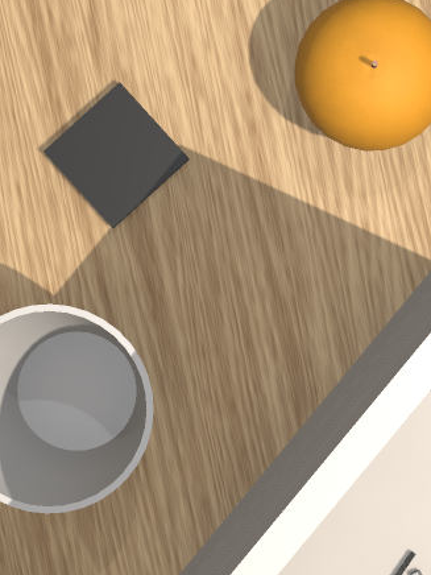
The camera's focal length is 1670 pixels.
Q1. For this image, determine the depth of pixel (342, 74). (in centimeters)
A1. 72.8cm

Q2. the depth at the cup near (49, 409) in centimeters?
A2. 80.2cm

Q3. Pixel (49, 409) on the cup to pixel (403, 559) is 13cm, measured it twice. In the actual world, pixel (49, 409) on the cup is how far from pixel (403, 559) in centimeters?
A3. 13cm

